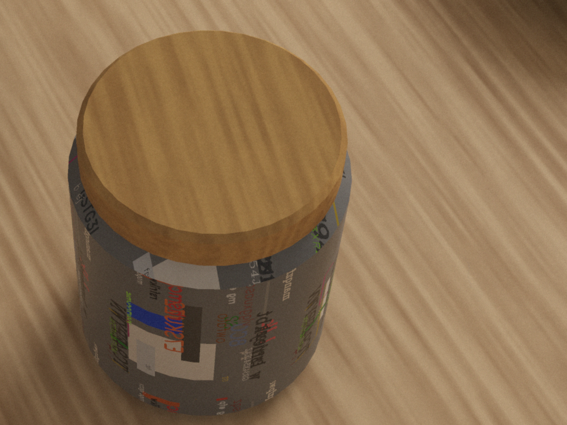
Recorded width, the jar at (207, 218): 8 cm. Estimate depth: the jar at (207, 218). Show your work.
Physical size ≈ 8.0 cm (your figure)
Edges: (73, 235), (347, 209)
Apparent size = √((347 - 73)² + (235 - 209)²) = 275 px
Focal length ≈ 1320 px
Distance from the camera = focal length · physical size / apparent size = 1320 · 8.0 / 275 = 38.4 cm
